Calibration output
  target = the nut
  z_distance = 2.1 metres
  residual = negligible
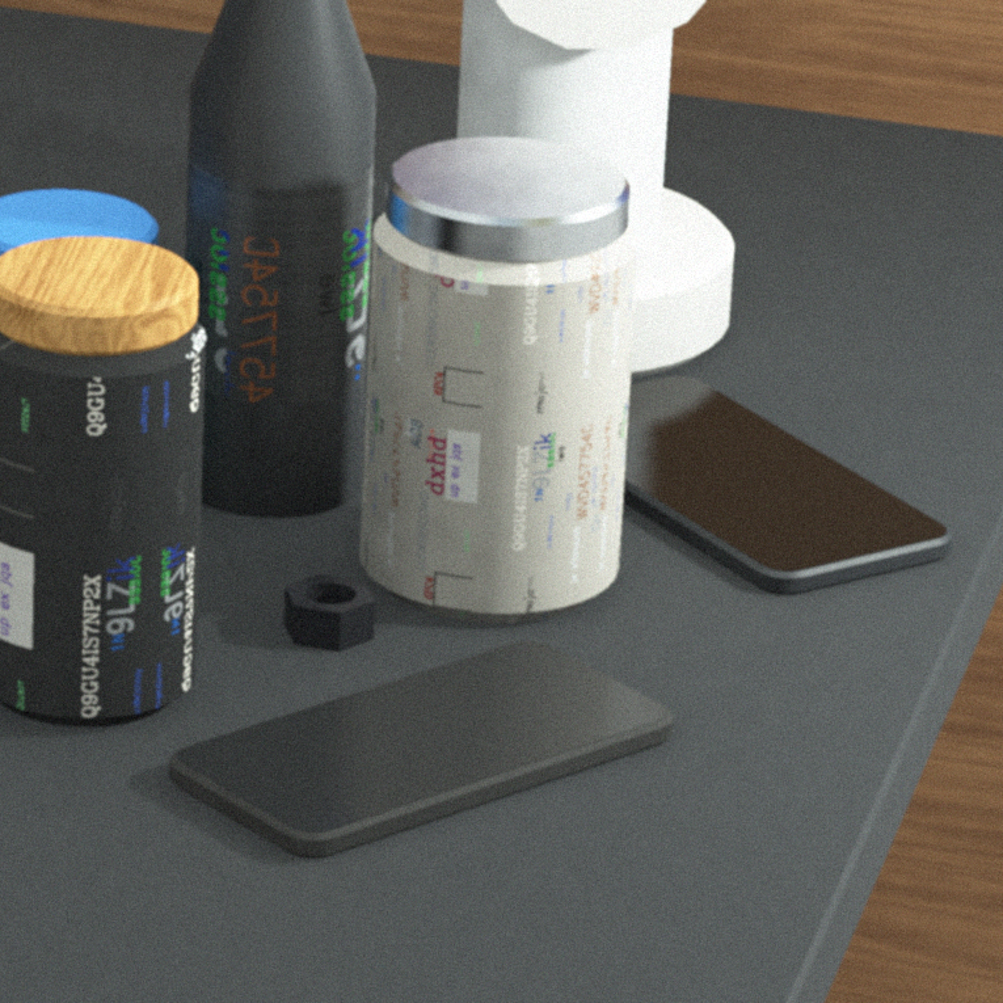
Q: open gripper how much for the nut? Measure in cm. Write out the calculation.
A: Distance from the camera ~ 210.0 cm (given)
Edges: (285, 611), (374, 614)
Size in the image = sqrt((374 - 285)**2 + (614 - 611)**2) = 89 px
Focal length ~ 5910 px
True size = distance from the camera * size in the image / focal length = 210.0 * 89 / 5910 = 3.2 cm
